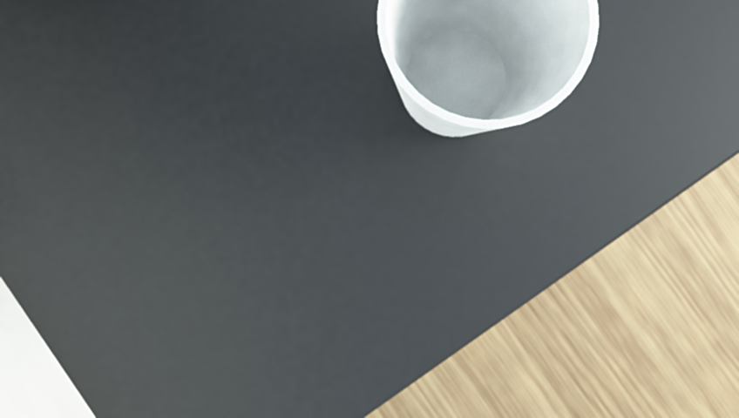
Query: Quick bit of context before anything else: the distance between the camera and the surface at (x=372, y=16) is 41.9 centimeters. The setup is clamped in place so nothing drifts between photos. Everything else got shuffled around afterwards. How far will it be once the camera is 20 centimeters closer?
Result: It works out to 21.9 centimeters.
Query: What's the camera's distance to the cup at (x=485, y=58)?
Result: The depth is 41.3 centimeters.
